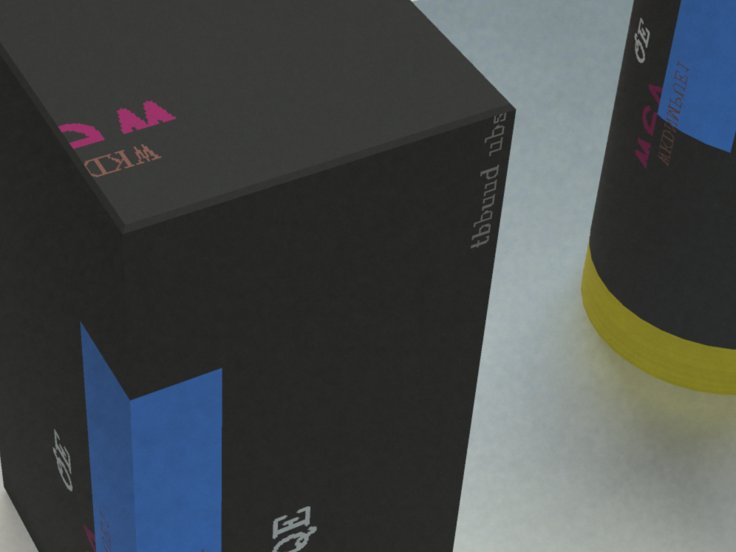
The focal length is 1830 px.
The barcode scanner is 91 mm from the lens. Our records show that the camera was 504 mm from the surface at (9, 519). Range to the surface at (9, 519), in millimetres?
504 mm
